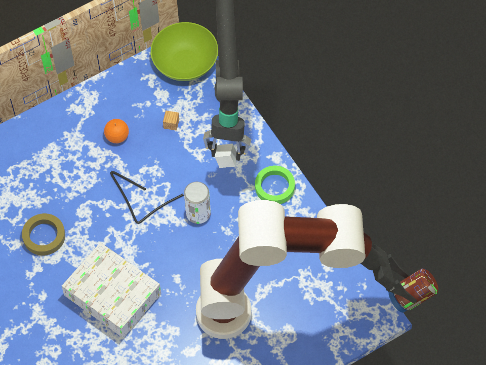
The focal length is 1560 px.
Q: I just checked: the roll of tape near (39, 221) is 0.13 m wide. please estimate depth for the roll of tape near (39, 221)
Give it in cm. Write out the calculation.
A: Real size = 13.0 cm, as given
Edge pixels: (23, 241), (64, 227)
Size in the image = sqrt((64 - 23)**2 + (241 - 227)**2) = 43 px
Depth = focal length * real size / size in the image = 1560 * 13.0 / 43 = 471.6 cm
